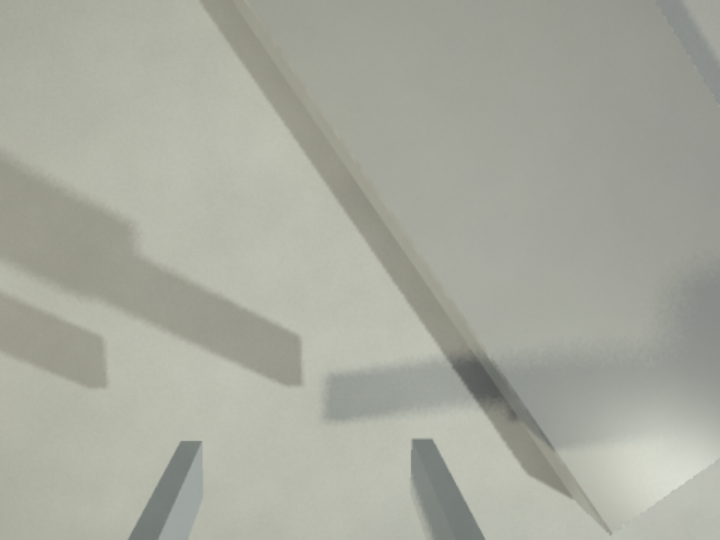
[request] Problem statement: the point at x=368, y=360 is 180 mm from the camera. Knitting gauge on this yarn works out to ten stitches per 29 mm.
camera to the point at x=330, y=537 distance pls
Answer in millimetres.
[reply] About 183 mm
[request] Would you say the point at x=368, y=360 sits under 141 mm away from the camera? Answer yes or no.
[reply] No
